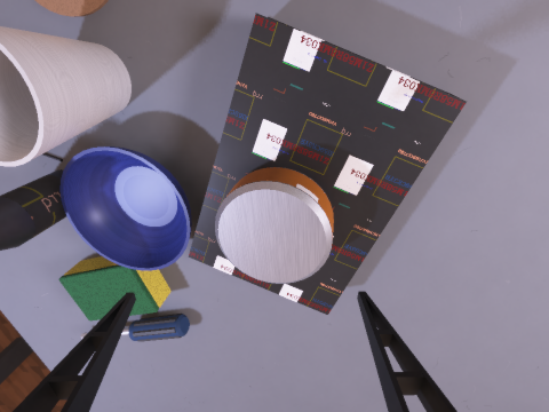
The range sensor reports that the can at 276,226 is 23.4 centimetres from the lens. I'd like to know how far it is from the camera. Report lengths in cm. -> 23.4 centimetres
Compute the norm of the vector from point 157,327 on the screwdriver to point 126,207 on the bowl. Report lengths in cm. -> 16 centimetres
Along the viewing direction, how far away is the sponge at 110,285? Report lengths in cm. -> 35.9 centimetres
